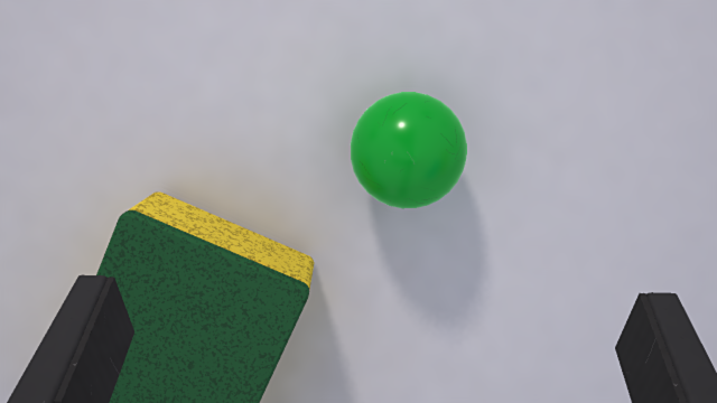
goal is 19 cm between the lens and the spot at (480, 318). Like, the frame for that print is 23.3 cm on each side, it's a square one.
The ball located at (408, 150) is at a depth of 21.7 cm.
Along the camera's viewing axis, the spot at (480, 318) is 27.5 cm out.
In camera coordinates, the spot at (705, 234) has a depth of 26.9 cm.
